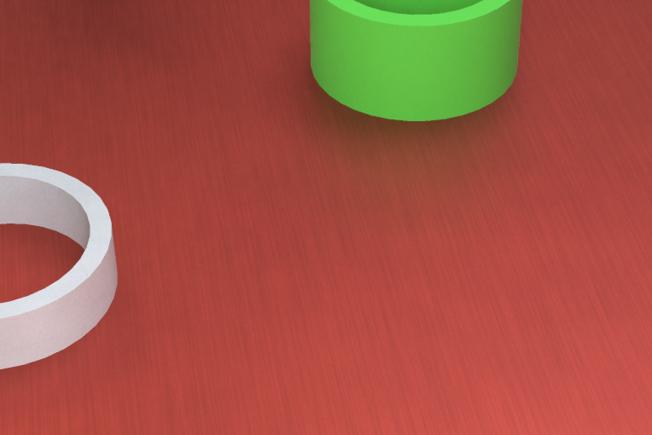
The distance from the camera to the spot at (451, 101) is 70.7 cm.
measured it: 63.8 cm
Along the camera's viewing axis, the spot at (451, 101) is 63.8 cm out.
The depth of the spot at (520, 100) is 65.2 cm.
